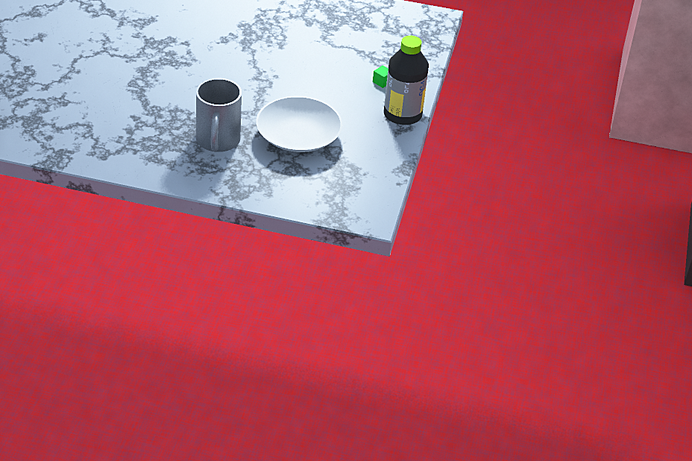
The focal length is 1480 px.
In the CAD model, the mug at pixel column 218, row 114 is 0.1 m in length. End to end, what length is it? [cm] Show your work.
True size ≈ 10.0 cm (your figure)
Answer: 10.0 cm
